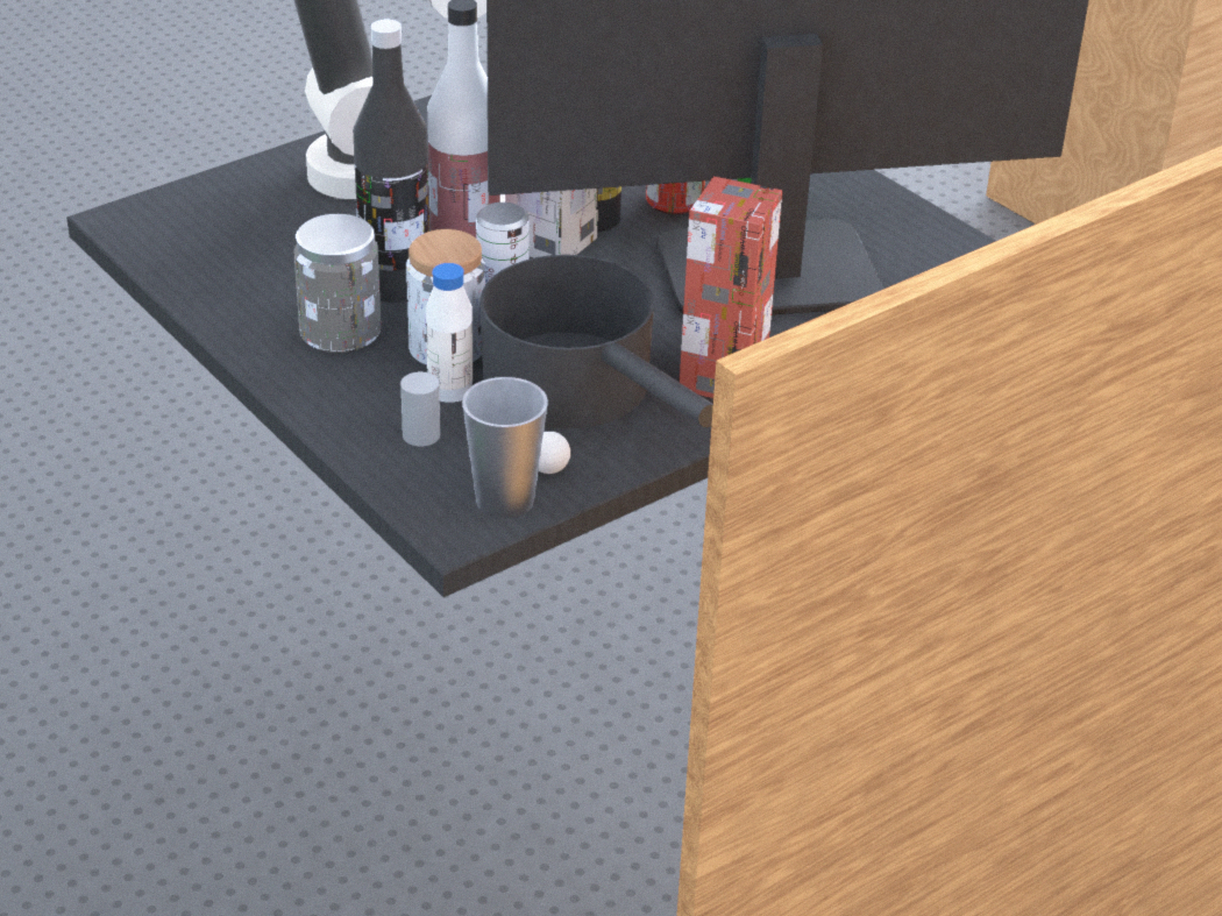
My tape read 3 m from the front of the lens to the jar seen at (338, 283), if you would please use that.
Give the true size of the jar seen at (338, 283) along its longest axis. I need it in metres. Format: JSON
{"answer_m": 0.19}

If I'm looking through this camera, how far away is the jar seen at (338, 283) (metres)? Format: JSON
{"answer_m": 3}

